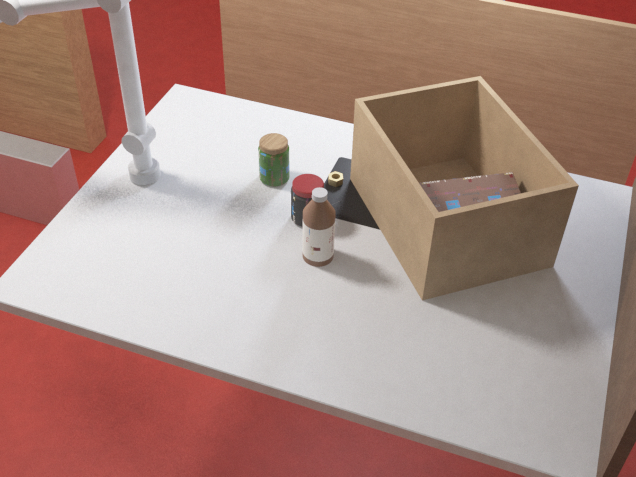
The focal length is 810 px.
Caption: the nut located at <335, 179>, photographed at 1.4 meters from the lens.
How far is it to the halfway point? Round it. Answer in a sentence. Going by the figure you gave, it's 0.7 meters.
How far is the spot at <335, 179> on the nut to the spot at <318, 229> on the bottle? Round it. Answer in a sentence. The straight-line distance between the spot at <335, 179> on the nut and the spot at <318, 229> on the bottle is 0.2 meters.
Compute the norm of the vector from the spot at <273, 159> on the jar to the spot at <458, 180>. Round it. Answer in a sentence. In the real scene, the spot at <273, 159> on the jar and the spot at <458, 180> are separated by 0.3 meters, point to point.
